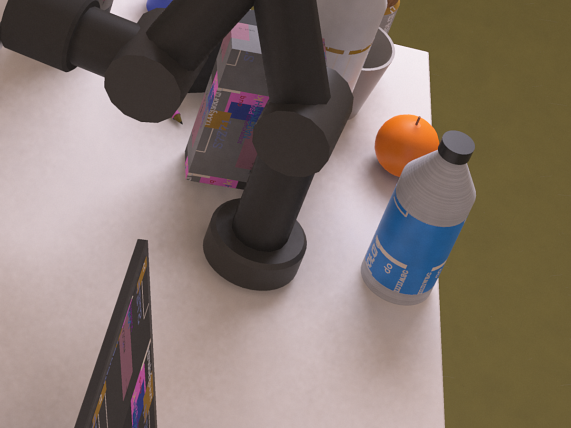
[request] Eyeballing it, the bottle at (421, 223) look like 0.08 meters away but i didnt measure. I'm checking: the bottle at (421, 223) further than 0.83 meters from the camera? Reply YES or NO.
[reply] YES
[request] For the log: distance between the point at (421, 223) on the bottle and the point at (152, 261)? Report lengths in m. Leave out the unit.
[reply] 0.24
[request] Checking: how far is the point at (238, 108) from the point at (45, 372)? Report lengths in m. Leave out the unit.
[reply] 0.32
